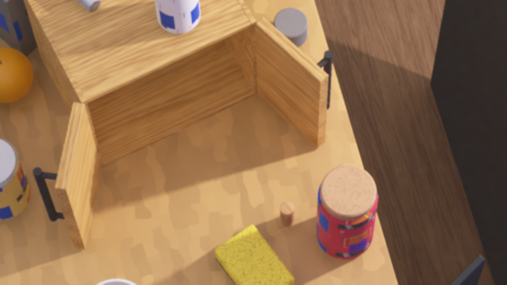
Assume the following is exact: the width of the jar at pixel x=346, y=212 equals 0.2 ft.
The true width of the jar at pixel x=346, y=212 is 0.2 ft.
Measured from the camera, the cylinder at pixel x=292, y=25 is 6.1 ft away.
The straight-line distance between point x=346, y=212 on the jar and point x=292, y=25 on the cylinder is 1 ft.
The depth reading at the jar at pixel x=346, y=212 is 5.5 ft.
